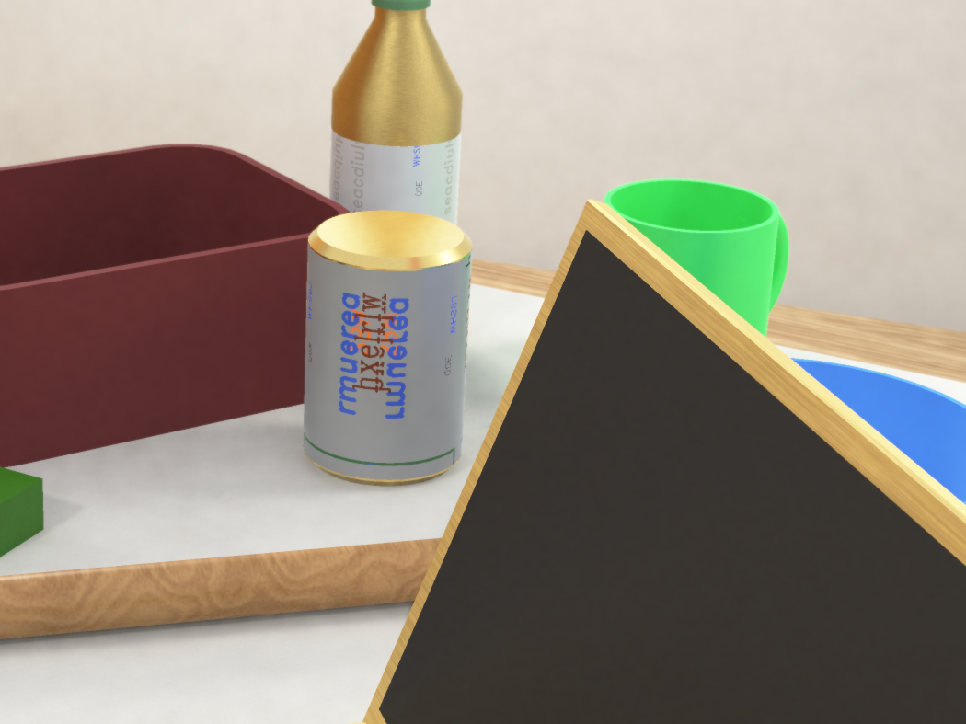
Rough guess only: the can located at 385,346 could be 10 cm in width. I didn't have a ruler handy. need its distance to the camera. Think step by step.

Actual size ≈ 7.3 cm
Edges: (305, 344), (466, 352)
Size in pixels = √((466 − 305)² + (352 − 344)²) = 161 px
Focal length ≈ 2260 px
Distance = focal length × actual size ÷ size in pixels = 2260 × 7.3 ÷ 161 = 102.5 cm
